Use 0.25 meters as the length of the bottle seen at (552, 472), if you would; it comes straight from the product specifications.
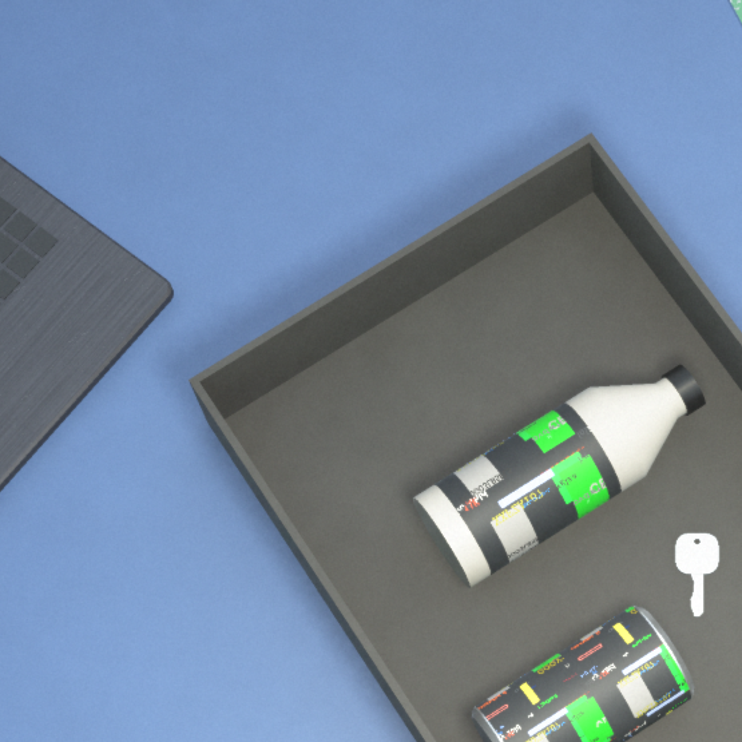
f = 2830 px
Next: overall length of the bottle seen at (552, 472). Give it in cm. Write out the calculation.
True size ~ 25.0 cm (given)
There's nothing to calculate: the length is 25.0 cm.
